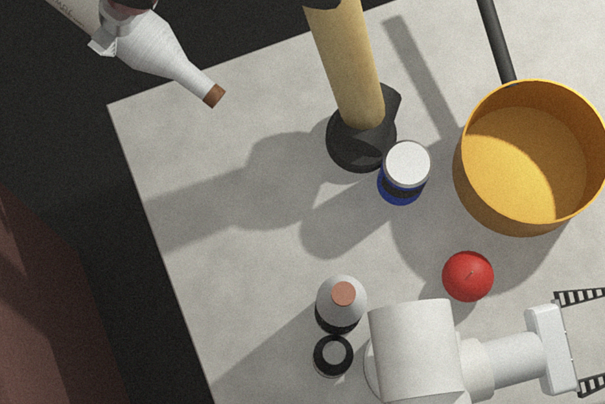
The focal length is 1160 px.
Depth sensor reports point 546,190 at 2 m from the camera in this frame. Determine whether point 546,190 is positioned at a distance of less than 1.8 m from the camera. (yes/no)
no

